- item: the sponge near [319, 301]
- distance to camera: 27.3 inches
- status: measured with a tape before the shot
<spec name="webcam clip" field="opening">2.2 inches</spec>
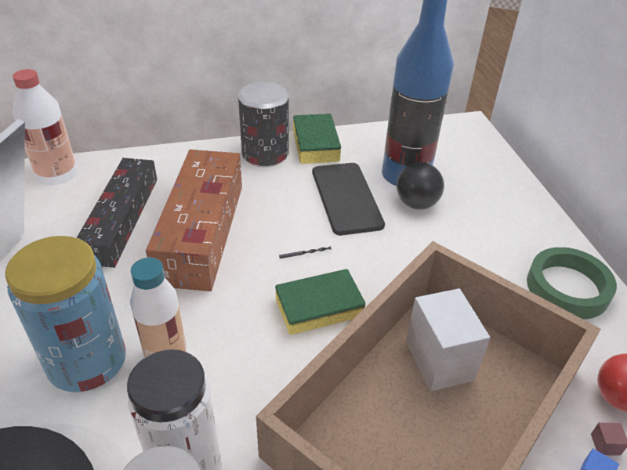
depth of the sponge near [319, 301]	27.3 inches
